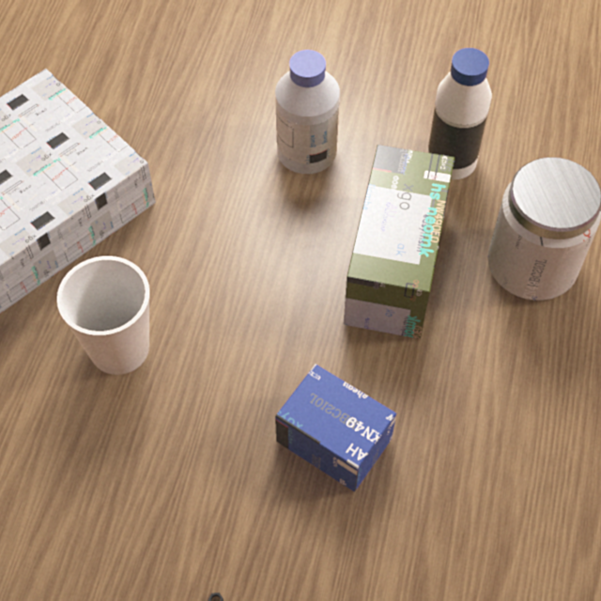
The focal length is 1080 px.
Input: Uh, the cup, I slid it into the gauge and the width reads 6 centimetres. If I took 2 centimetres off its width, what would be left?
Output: 4 centimetres.
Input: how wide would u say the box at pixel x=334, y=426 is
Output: Approx. 7.1 centimetres.
